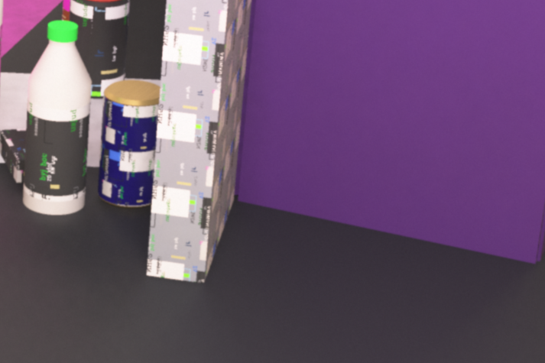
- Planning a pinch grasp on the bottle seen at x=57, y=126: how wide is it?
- Looks like 0.06 meters.
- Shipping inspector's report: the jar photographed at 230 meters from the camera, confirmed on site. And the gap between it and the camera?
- 230 meters can't be right. It looks like about 2.27 meters.
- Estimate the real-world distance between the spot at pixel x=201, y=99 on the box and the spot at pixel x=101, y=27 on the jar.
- Around 0.48 meters, point to point.
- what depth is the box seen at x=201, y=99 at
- It's about 1.81 meters away.
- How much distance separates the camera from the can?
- About 1.99 meters from the camera.
